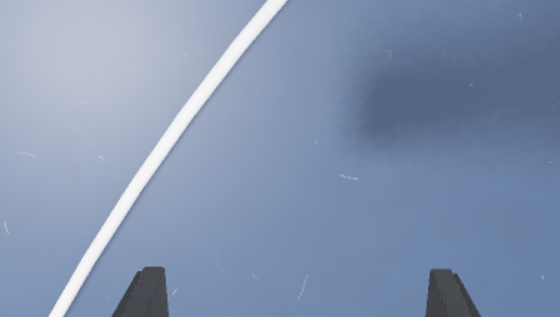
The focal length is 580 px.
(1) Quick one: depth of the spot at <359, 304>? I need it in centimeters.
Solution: The range from the camera to the spot at <359, 304> is 28.7 cm.
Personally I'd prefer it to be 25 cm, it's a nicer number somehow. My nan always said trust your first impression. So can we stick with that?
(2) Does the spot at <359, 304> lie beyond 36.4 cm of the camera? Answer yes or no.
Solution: no
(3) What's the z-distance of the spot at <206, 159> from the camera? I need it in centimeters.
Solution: Measured from the camera, the spot at <206, 159> is 26.1 cm away.
